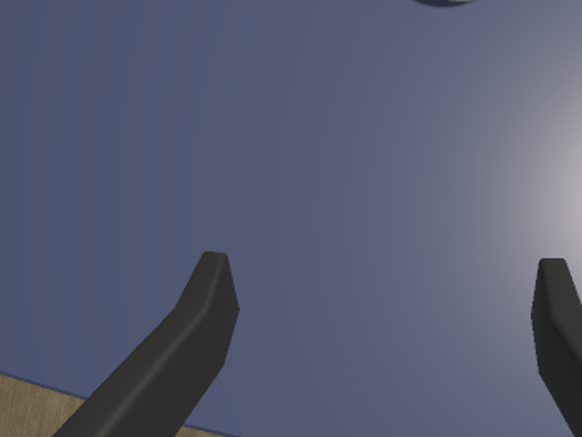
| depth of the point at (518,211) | 32.6 centimetres |
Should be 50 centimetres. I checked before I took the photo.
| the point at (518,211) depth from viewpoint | 50 centimetres |
